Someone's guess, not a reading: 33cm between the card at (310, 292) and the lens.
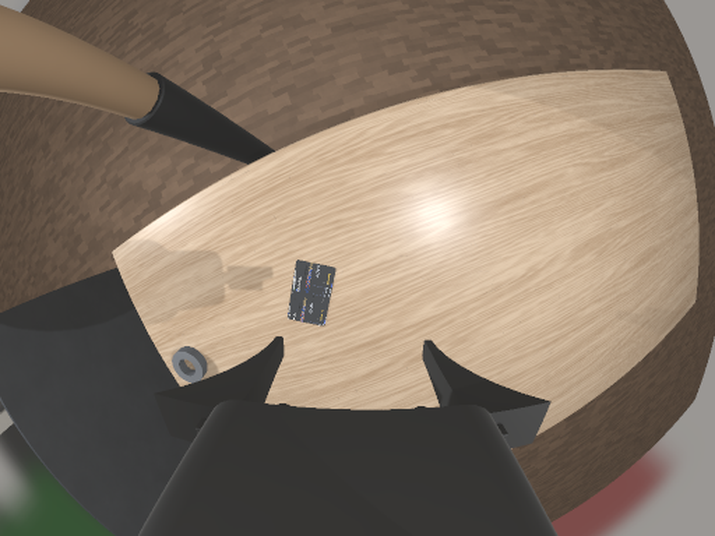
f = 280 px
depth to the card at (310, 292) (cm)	37.9
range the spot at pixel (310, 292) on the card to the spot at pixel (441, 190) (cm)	22.1
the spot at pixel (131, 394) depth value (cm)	45.6
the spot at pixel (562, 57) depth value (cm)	103.3
